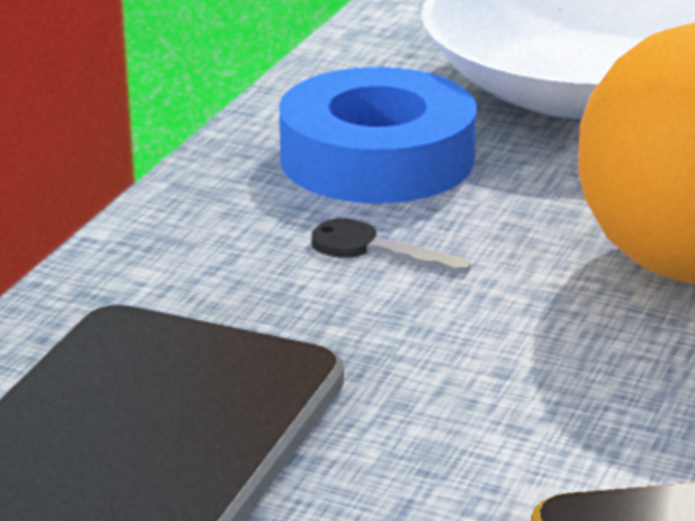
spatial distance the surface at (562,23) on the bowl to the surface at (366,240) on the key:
17.5cm
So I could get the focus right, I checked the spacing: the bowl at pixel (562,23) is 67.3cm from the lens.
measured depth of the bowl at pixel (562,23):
67.3cm
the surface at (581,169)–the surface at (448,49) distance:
10.4cm
